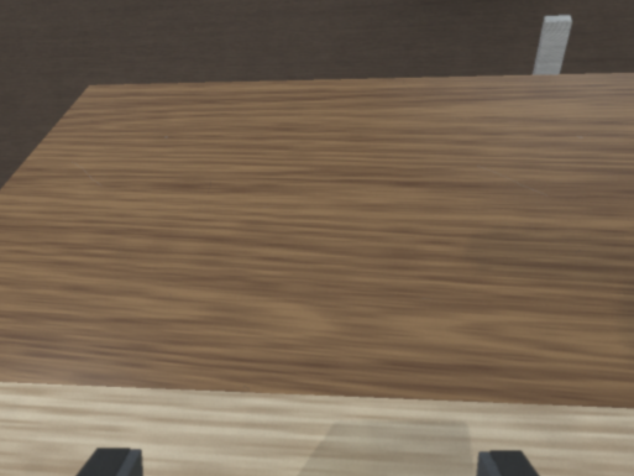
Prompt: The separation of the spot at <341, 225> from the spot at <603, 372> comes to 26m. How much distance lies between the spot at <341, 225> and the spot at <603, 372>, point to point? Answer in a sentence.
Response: About 0.16m, going by the photo. Is 26m a typo?

